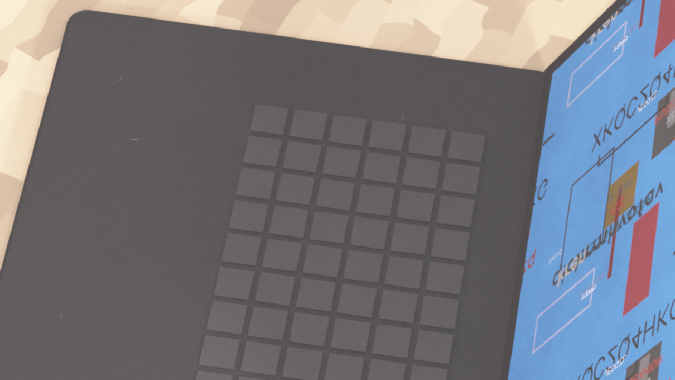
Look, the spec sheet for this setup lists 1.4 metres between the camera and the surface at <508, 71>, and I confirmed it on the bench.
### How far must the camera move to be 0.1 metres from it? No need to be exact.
1.3 metres

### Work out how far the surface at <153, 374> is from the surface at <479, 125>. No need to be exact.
0.2 metres

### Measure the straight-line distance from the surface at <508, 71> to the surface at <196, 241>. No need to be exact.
0.2 metres

